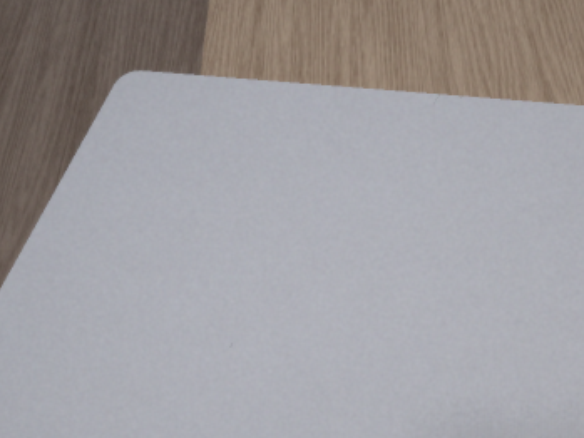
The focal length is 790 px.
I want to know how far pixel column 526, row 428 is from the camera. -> It's roughly 0.413 m from the lens.
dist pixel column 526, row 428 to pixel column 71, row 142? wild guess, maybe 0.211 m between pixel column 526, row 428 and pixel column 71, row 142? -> They're about 1.397 m apart.
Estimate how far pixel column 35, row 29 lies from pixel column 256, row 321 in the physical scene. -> Around 1.614 m.
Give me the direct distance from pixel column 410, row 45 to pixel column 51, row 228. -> That's roughly 0.296 m.
